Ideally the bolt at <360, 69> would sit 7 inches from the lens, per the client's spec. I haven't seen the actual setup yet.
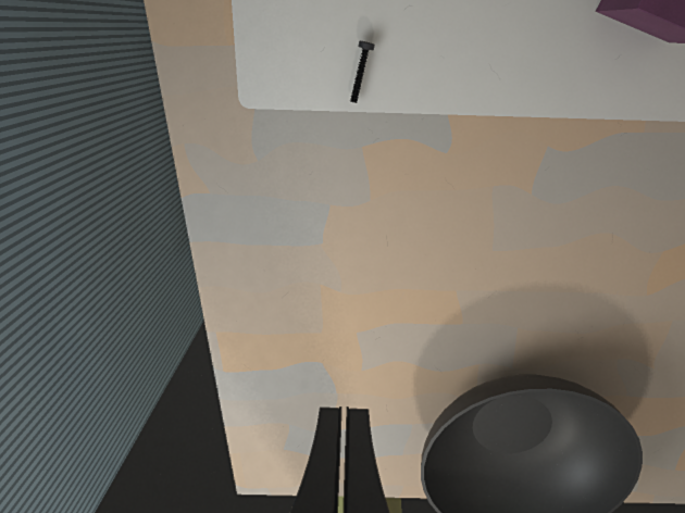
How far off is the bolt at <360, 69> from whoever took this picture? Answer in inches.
13.4
